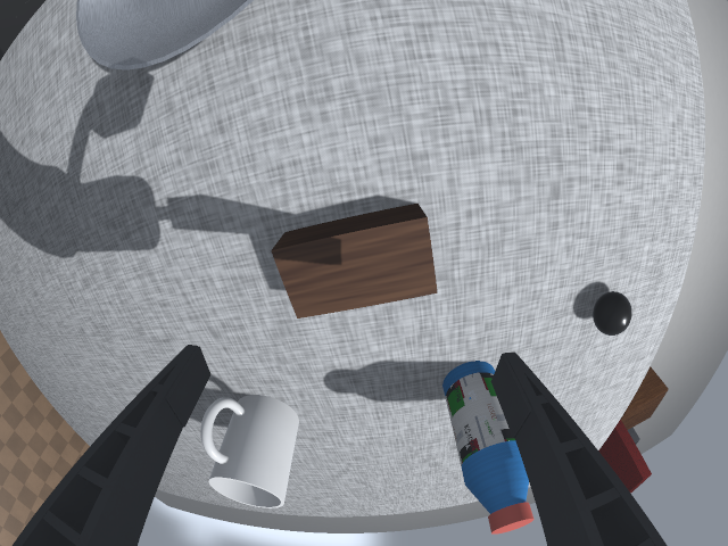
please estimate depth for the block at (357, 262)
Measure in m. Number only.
0.169

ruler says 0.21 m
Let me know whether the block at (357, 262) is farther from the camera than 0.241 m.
no

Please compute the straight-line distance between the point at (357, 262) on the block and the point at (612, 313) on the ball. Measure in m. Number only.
0.269

